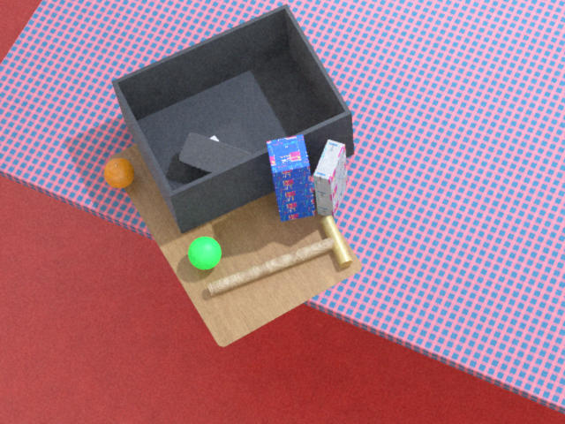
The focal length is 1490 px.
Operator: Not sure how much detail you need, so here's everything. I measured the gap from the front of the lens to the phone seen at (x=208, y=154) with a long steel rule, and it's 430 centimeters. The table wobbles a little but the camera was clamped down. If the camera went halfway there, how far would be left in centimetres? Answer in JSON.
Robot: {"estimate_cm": 215}
